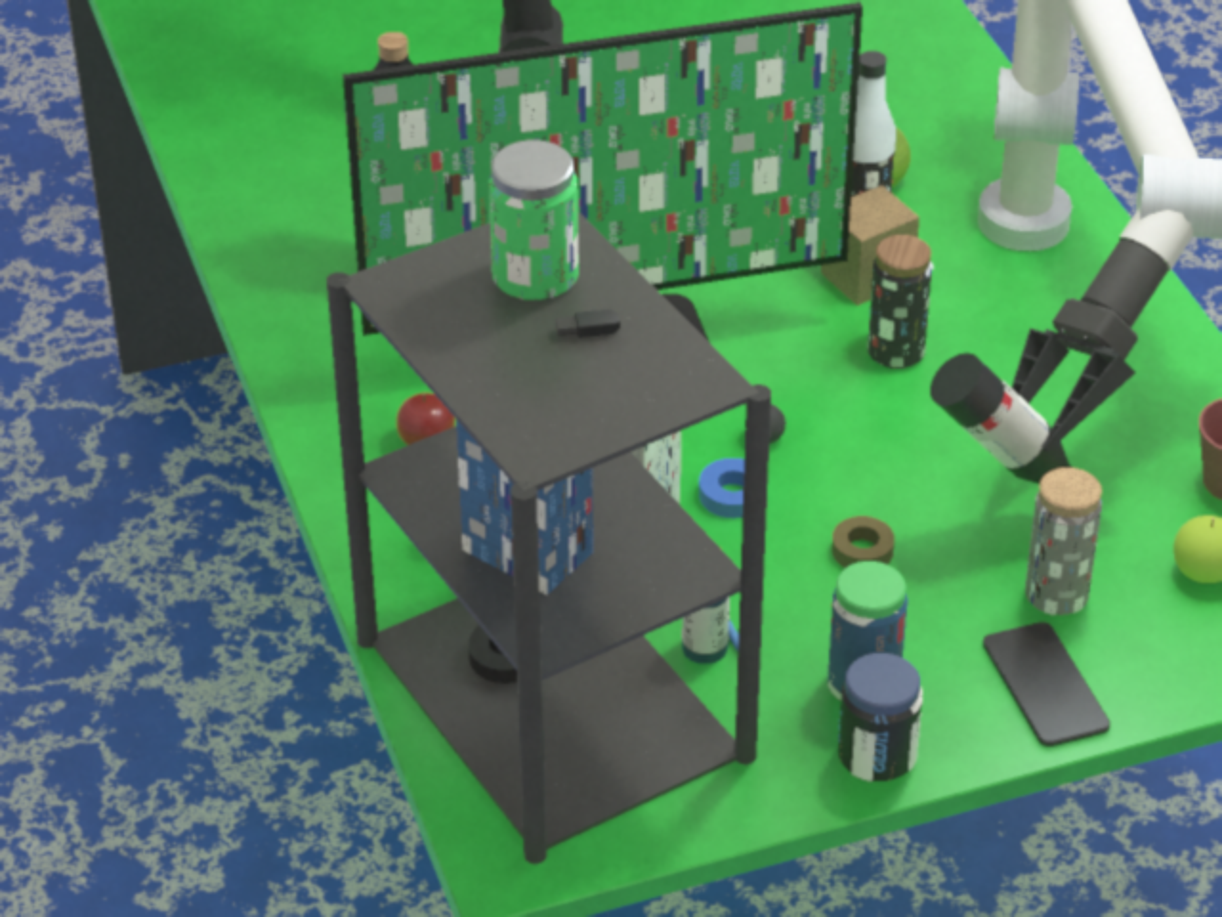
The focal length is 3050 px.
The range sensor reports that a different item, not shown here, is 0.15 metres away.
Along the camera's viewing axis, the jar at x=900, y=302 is 3.17 metres out.
